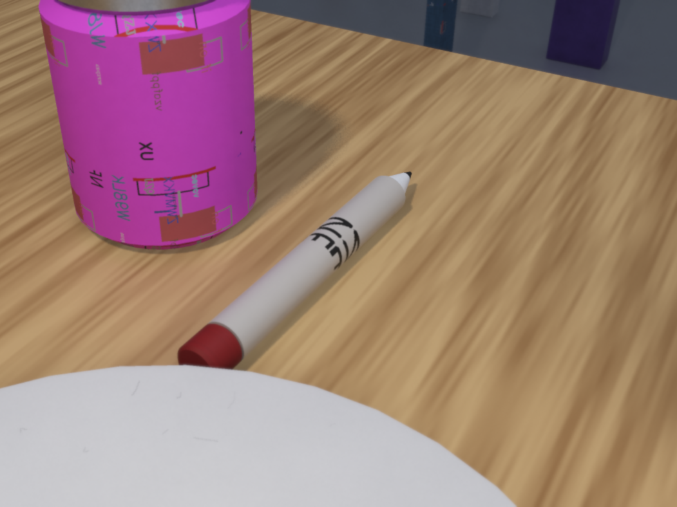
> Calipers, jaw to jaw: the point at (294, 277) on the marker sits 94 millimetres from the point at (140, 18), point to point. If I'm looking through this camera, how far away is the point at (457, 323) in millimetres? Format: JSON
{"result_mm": 287}
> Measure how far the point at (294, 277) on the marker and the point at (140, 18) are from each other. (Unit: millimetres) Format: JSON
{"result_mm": 94}
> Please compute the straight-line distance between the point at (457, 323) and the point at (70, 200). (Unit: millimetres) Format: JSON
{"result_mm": 162}
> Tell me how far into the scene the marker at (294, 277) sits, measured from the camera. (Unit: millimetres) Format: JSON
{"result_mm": 282}
